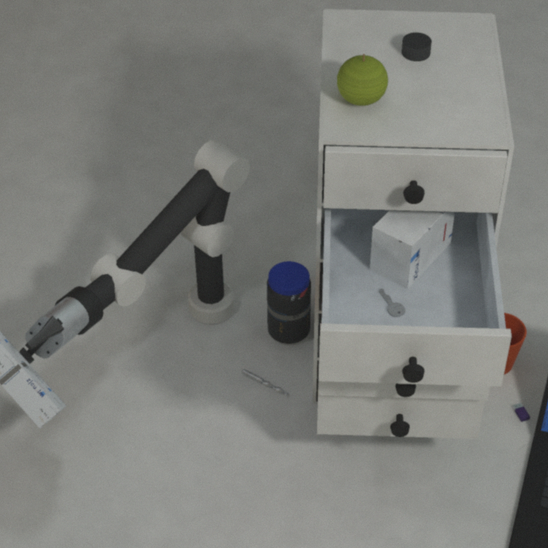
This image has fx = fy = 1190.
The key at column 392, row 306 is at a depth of 1.59 m.
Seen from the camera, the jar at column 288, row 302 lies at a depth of 1.9 m.
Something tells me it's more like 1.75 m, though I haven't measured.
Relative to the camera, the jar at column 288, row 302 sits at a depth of 1.9 m.
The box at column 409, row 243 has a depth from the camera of 1.56 m.
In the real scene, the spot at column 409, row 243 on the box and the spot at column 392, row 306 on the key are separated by 0.09 m, point to point.
